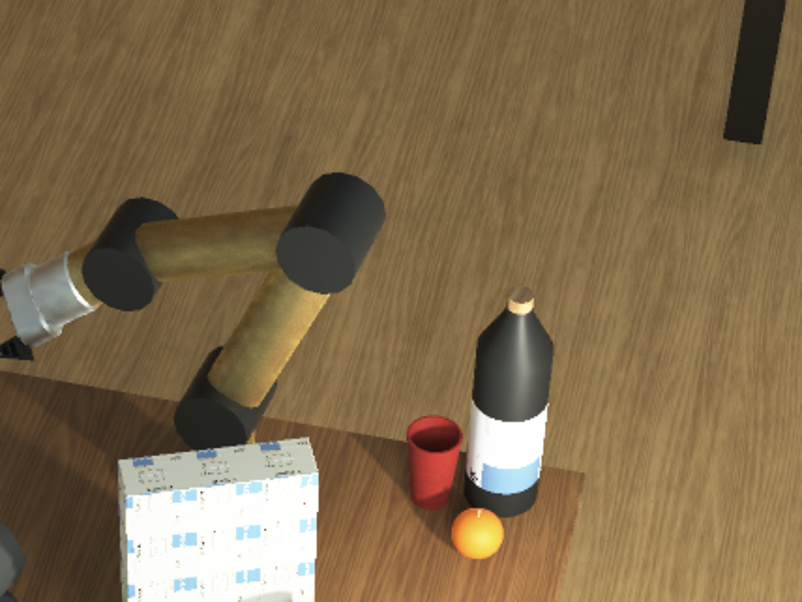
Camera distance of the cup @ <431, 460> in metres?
That's 3.31 m.
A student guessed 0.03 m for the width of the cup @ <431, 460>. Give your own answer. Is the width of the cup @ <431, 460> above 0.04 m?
yep
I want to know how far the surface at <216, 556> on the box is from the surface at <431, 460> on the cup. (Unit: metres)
~0.36 m
